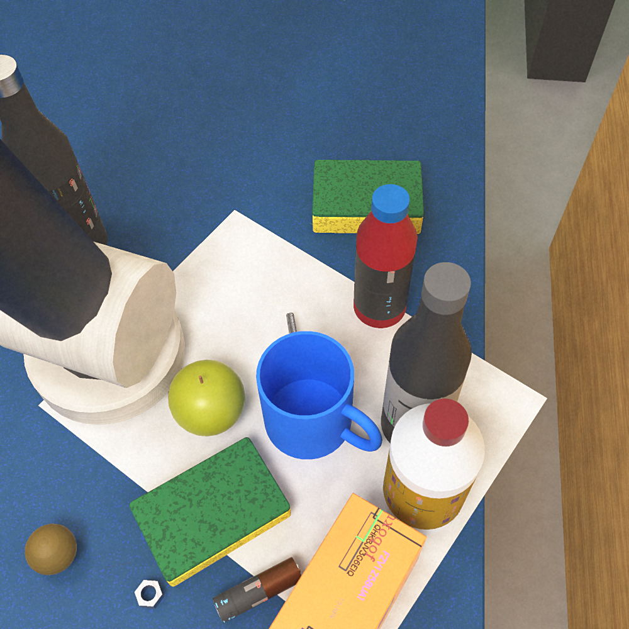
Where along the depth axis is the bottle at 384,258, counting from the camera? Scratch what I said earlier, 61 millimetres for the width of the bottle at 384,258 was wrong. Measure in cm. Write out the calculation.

Physical span ≈ 5.0 cm
Endpoints: (356, 251), (413, 260)
Span in the image = √((413 - 356)² + (260 - 251)²) = 58 px
Focal length ≈ 770 px
Depth = focal length × physical span / span in the image = 770 × 5.0 / 58 = 66.4 cm
